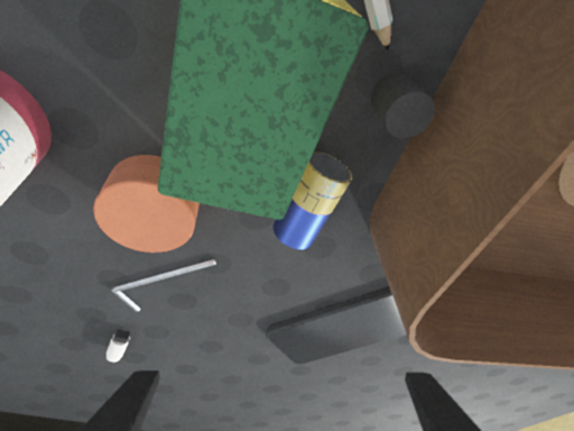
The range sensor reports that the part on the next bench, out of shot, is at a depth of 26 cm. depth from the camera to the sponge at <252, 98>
12 cm
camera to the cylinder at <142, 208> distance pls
17 cm
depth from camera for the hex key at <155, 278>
24 cm
